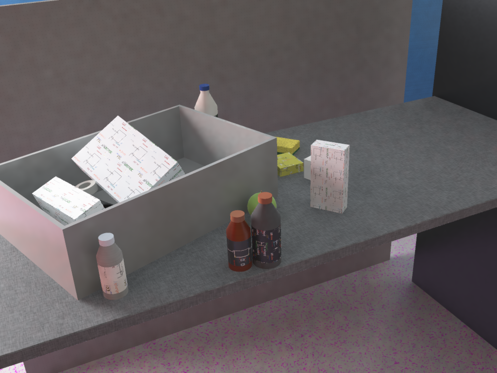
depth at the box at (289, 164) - 165 cm
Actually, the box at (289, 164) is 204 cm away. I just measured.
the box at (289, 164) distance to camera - 204 cm
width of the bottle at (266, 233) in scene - 8 cm
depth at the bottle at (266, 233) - 149 cm
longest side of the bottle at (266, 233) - 21 cm
